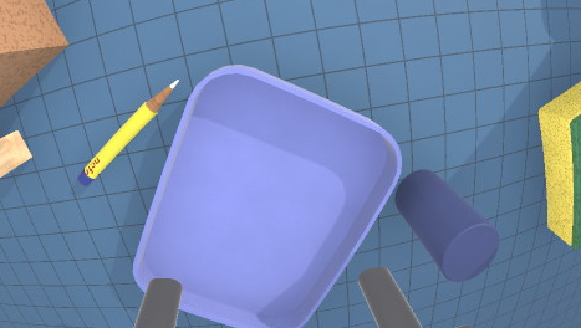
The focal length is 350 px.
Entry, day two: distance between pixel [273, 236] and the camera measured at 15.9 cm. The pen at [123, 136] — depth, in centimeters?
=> About 13.2 cm.
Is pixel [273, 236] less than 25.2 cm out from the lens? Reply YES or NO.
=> YES.
